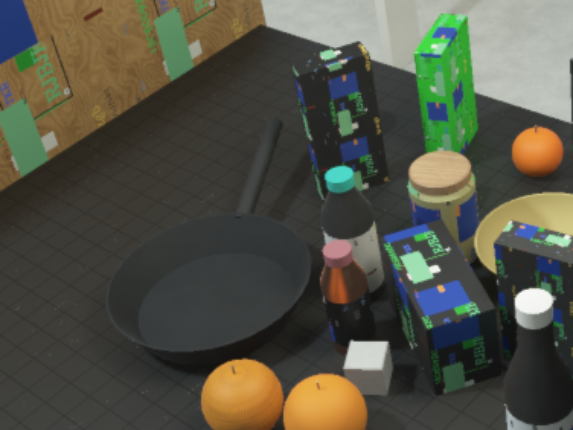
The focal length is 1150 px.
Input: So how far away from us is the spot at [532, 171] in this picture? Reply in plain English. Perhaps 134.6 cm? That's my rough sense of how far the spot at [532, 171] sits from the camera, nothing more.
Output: Around 140.6 cm.
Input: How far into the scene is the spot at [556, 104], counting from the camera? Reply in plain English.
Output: 270.4 cm, roughly.
